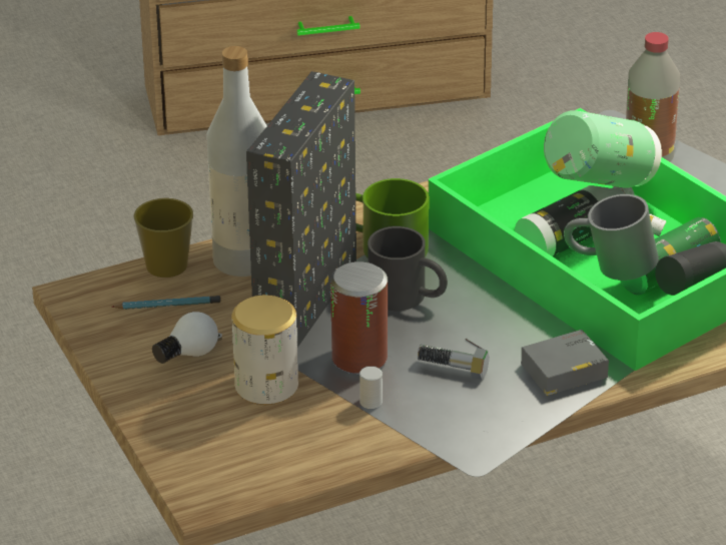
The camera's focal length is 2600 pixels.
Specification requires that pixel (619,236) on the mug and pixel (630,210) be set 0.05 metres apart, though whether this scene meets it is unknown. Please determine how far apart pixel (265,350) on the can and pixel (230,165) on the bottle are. ~0.27 metres
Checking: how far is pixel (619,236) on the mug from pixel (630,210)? ~0.07 metres
